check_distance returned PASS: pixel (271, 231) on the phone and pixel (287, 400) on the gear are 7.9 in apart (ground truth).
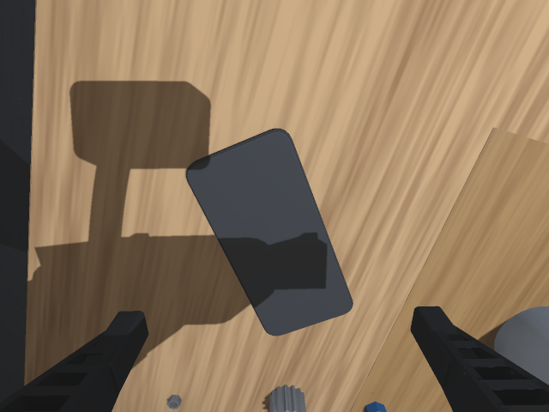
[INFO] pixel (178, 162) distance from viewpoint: 10.1 in
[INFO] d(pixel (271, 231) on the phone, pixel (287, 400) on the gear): 7.9 in
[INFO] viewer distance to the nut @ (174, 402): 13.6 in
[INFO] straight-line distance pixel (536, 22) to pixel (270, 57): 7.9 in
